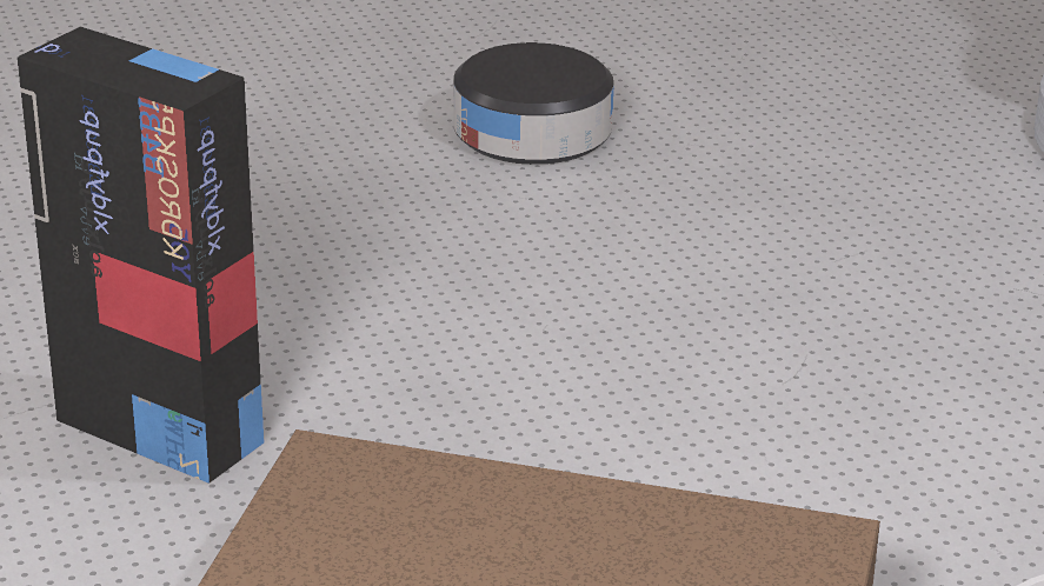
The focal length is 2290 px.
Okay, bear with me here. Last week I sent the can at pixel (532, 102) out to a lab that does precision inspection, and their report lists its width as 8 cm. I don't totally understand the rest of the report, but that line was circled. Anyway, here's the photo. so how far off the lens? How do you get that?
Actual size = 8.0 cm (given)
Edges: (453, 103), (612, 103)
Size in pixels = 612 − 453 = 159 px
Depth = focal length × actual size / size in pixels = 2290 × 8.0 / 159 = 115.2 cm
